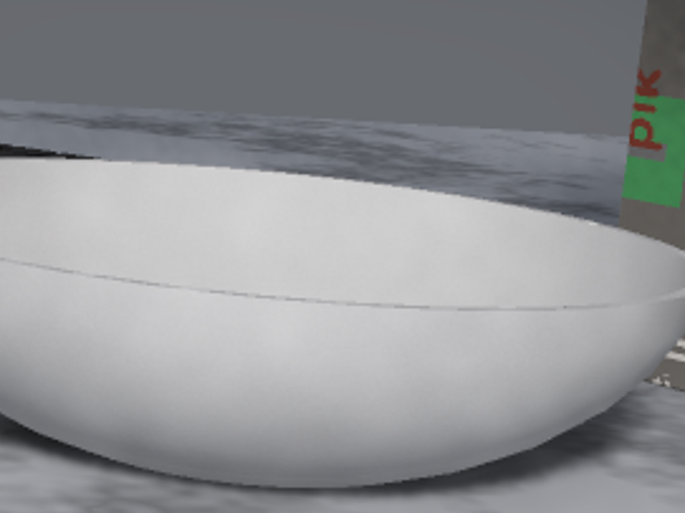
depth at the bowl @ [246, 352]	391 millimeters
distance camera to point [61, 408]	416 millimeters
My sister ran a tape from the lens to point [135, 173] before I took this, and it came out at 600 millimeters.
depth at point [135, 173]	600 millimeters
